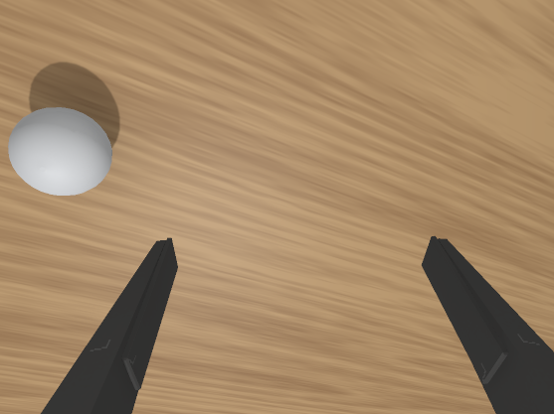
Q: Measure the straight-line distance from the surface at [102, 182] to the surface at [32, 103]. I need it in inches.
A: 2.7 inches
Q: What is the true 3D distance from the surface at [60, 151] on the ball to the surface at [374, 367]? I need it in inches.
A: 16.1 inches
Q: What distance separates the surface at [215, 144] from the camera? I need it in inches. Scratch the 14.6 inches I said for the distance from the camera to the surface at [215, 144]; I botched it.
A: 10.2 inches
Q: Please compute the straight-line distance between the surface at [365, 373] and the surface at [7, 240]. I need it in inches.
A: 16.1 inches
